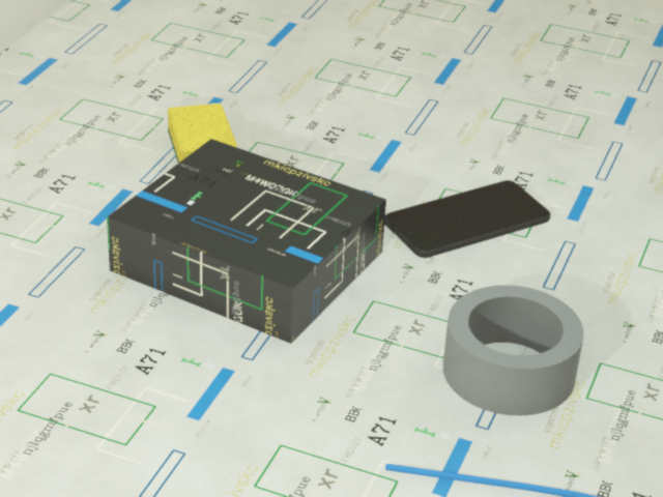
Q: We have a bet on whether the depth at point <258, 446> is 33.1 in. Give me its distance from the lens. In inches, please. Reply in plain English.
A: The depth is 43.1 in.
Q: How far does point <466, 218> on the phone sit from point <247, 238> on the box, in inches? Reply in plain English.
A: Just about 9.3 in.
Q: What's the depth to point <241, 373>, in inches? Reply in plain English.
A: Roughly 45.8 in.
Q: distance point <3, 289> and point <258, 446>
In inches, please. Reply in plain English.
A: About 11.6 in, straight-line.
